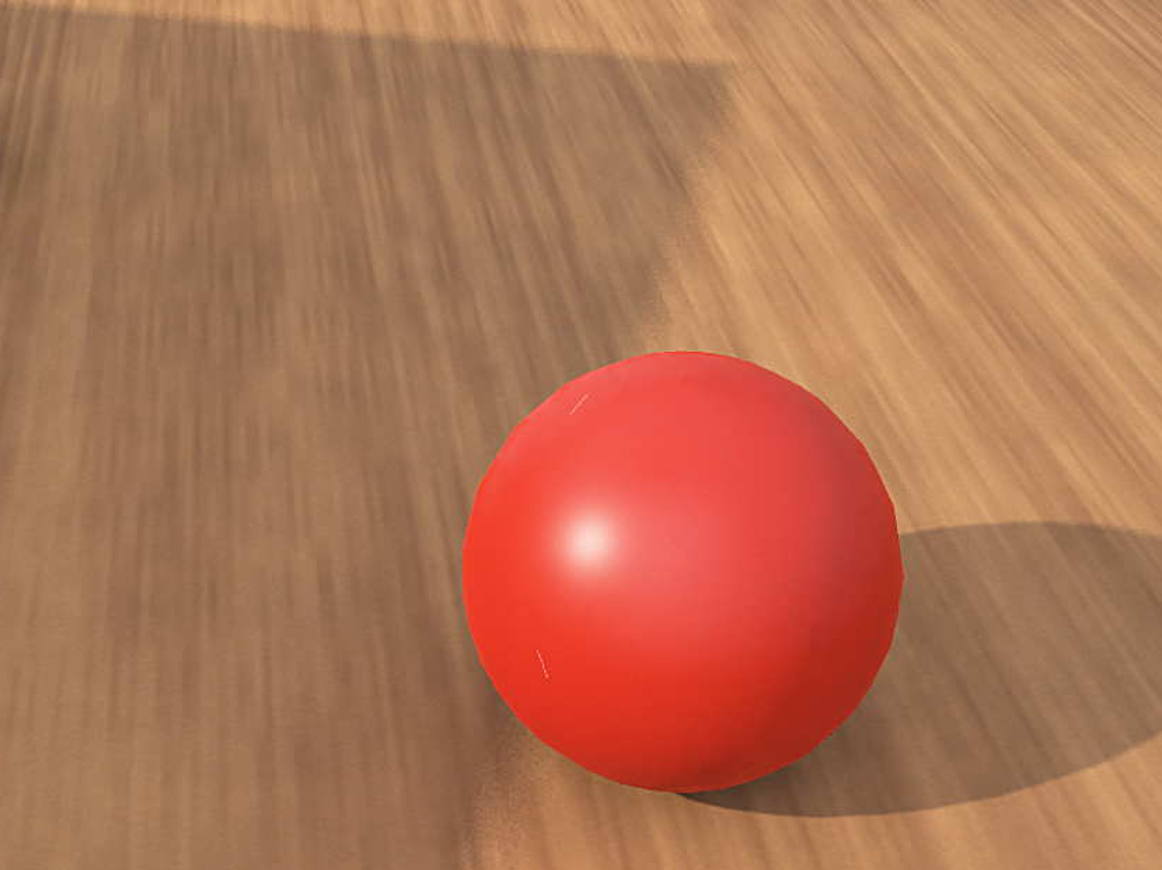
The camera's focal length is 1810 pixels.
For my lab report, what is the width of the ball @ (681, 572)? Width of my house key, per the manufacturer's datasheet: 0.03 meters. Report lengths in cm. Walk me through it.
Depth ≈ 22.3 cm
Opposite edges: (496, 456), (870, 686)
Size in the image = √((870 − 496)² + (686 − 456)²) = 439 px
True size = depth × size in the image ÷ focal length = 22.3 × 439 ÷ 1810 = 5.4 cm
